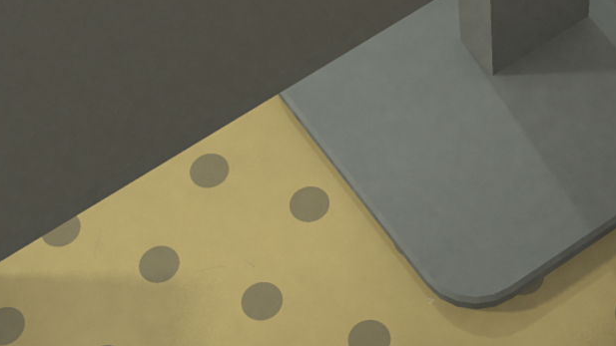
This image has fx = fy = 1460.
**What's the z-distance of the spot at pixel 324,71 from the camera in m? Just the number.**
0.673

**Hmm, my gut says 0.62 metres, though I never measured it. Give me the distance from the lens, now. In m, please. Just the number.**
0.673

